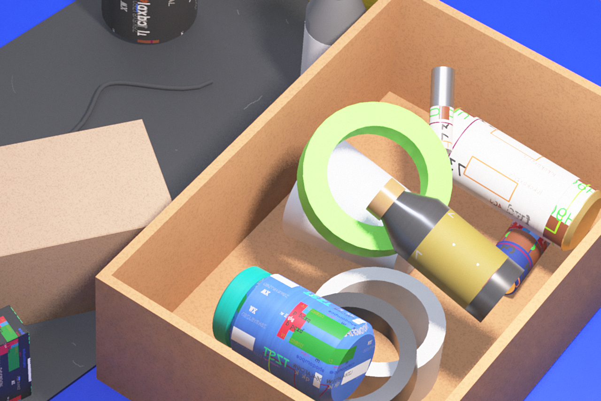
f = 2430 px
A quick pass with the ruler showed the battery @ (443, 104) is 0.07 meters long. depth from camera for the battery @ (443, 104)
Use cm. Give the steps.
Physical size = 7.0 cm (your figure)
Endpoints: (440, 139), (443, 66)
Size in pixels = sqrt((443 - 440)**2 + (139 - 66)**2) = 73 px
Depth = focal length * physical size / size in pixels = 2430 * 7.0 / 73 = 233.0 cm
